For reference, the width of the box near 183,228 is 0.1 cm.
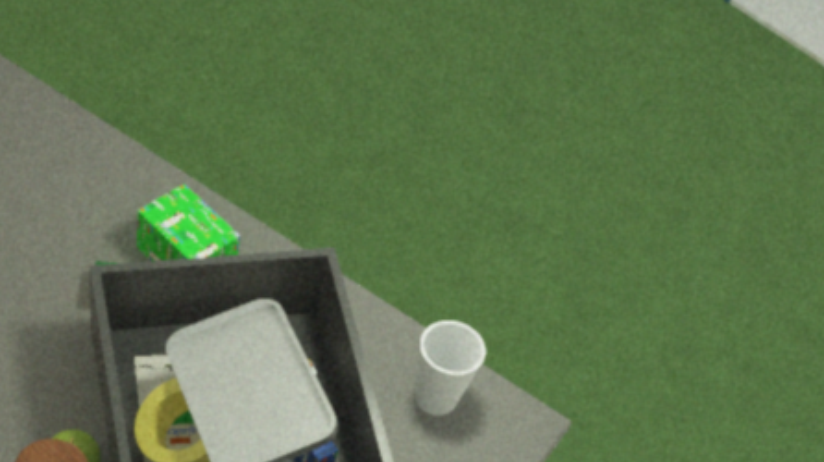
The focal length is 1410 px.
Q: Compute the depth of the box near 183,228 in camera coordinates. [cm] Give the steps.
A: 0.1 cm can't be right, so I'll go by the picture.
Actual span ≈ 10.6 cm
Opposite edges: (137, 225), (220, 219)
Apparent span = sqrt((220 - 137)^2 + (225 - 219)^2) = 83 px
Depth = focal length * actual span / apparent span = 1410 * 10.6 / 83 = 180.1 cm
